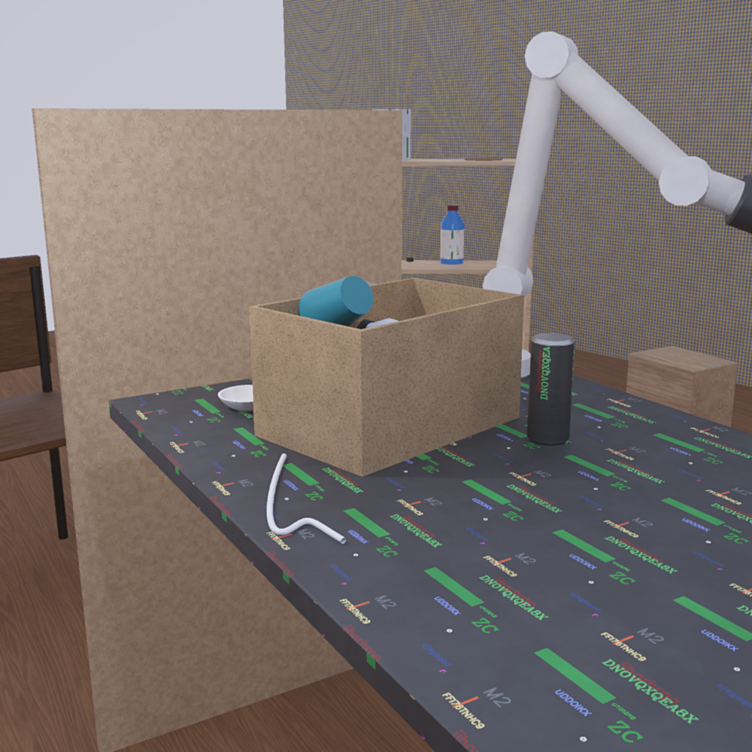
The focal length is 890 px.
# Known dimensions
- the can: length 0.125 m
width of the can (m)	0.047
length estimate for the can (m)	0.125
